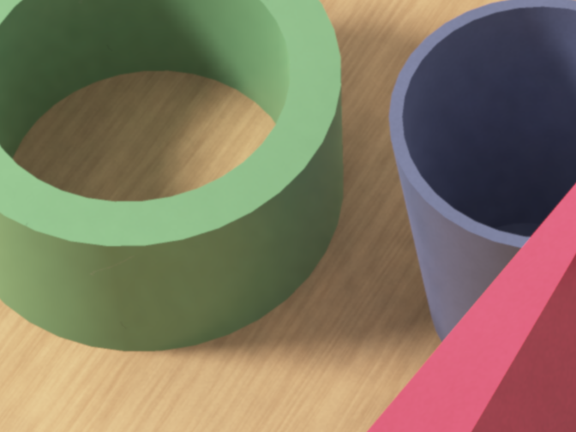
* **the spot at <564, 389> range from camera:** 14 inches
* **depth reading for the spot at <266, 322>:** 23.5 inches
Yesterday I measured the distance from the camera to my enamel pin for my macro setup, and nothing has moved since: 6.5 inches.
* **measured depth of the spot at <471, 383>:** 13.7 inches
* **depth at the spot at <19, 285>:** 23 inches
